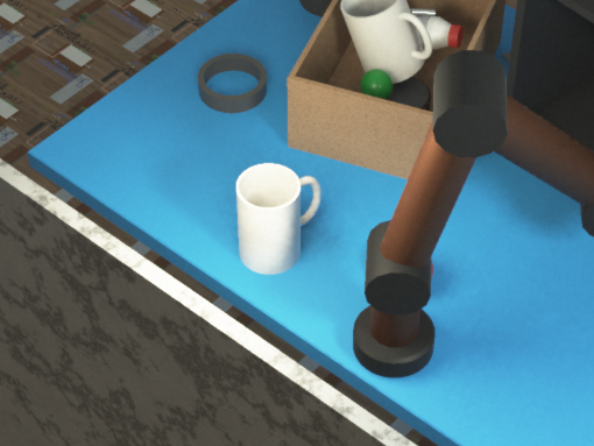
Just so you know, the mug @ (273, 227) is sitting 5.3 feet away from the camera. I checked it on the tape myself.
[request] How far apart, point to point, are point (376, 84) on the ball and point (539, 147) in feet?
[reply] 1.3
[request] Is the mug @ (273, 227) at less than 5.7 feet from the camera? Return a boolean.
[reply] True
